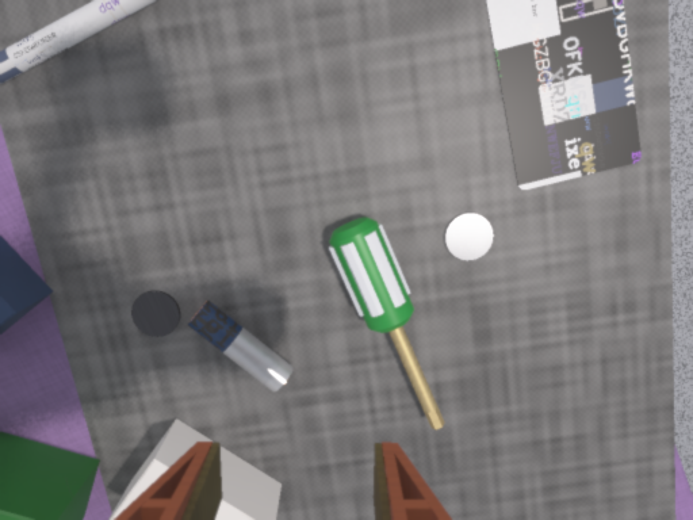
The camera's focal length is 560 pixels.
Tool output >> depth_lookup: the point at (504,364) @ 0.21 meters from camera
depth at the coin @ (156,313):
0.202 meters
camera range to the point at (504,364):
0.21 meters
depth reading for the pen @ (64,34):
0.174 meters
